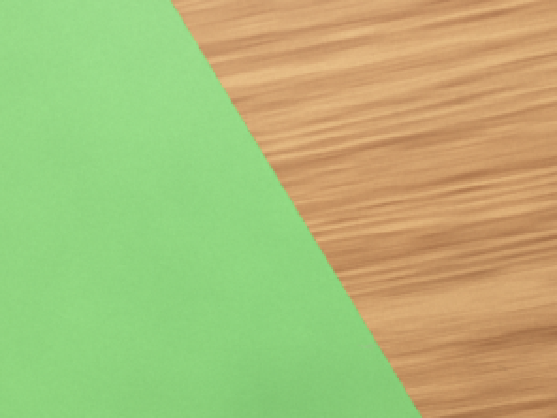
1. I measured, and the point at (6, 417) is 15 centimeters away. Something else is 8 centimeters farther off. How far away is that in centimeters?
23 centimeters
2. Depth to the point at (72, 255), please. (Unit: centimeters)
13.4 centimeters
